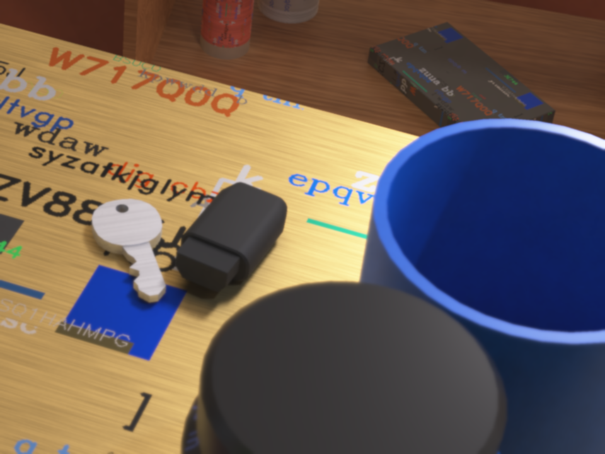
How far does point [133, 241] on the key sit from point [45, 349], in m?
0.048
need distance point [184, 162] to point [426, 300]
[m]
0.192
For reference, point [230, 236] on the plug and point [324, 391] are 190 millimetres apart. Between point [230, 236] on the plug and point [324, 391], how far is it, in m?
0.19
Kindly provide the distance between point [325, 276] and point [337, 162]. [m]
0.056
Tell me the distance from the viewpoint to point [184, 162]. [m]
0.517
